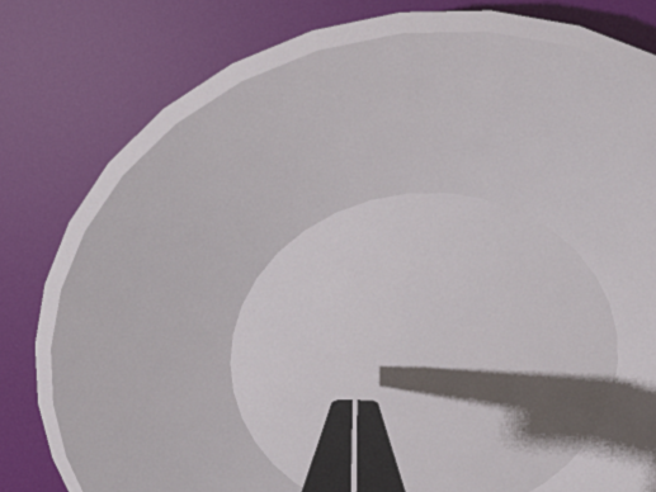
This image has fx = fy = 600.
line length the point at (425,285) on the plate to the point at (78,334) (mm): 72
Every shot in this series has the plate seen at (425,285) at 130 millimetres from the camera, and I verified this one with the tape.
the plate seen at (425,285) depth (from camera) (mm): 130
